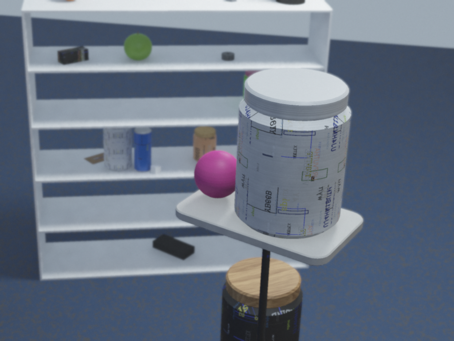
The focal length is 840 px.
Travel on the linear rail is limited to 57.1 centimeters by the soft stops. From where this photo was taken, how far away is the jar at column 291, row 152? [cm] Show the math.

Actual size ≈ 8.4 cm
Opposite edges: (236, 150), (346, 156)
Apparent size = √((346 - 236)² + (156 - 150)²) = 110 px
Depth = focal length · actual size / apparent size = 840 · 8.4 / 110 = 64.1 cm
